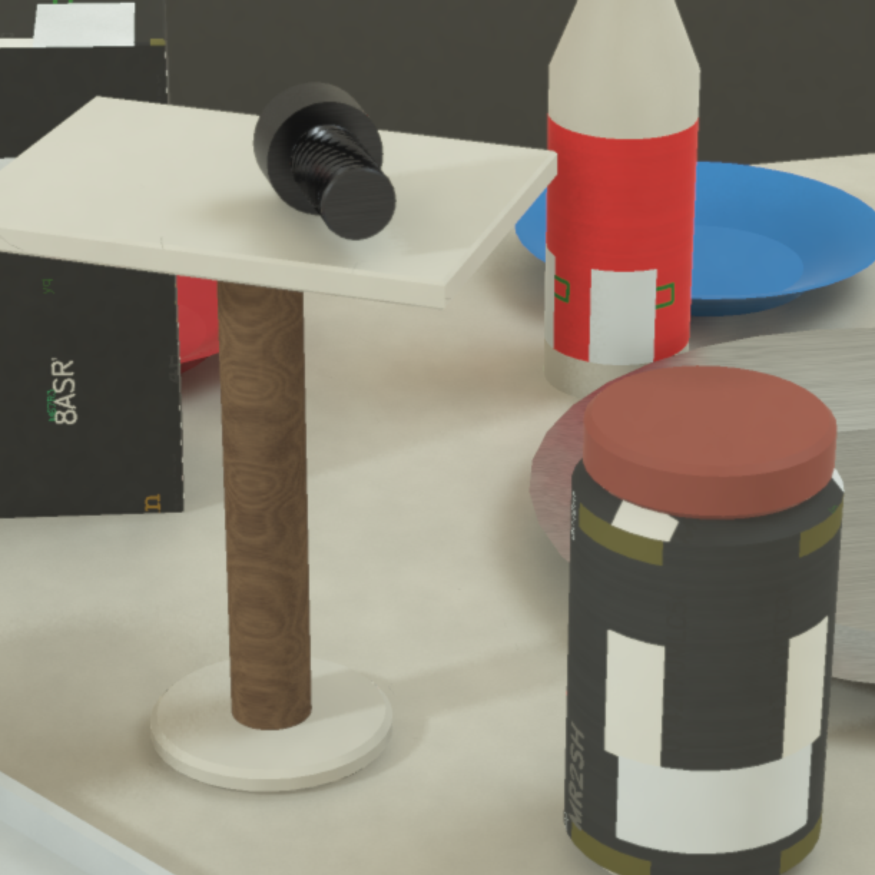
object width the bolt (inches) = 1.2
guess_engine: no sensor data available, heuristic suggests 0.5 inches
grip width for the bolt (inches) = 1.2
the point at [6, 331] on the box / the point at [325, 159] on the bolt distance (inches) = 9.8
